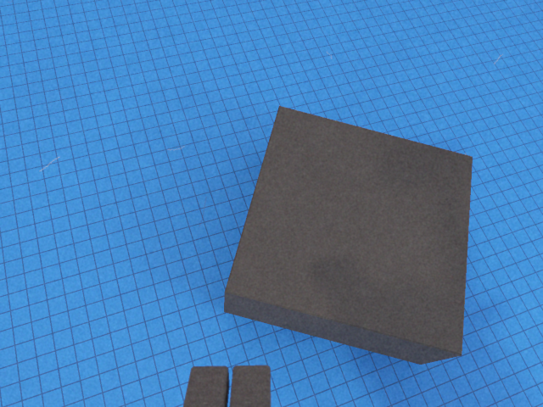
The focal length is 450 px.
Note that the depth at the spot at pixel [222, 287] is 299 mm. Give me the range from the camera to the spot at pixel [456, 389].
The camera is 287 mm from the spot at pixel [456, 389].

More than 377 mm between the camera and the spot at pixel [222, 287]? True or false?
false

